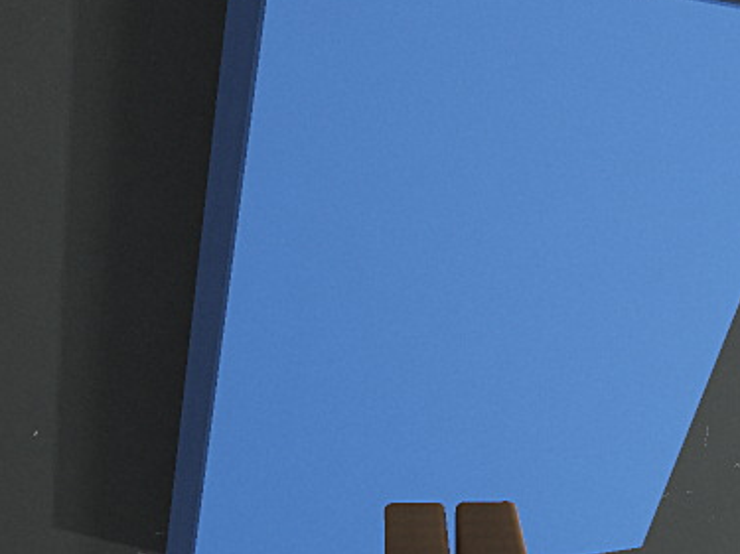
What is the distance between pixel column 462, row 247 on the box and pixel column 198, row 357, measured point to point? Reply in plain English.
roughly 0.067 metres

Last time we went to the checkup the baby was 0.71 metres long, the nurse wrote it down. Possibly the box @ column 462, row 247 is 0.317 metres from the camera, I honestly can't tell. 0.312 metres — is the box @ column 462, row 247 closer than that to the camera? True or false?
true

